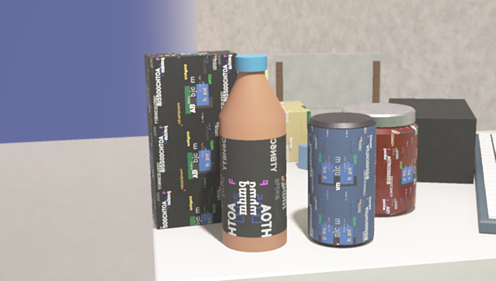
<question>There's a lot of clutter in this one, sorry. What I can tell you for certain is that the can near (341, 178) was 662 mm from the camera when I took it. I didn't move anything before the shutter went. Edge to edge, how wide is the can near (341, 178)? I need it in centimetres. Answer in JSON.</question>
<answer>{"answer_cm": 6.4}</answer>
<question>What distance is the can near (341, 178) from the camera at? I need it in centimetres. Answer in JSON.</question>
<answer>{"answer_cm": 66.2}</answer>
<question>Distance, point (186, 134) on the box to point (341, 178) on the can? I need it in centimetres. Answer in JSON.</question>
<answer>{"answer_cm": 17}</answer>
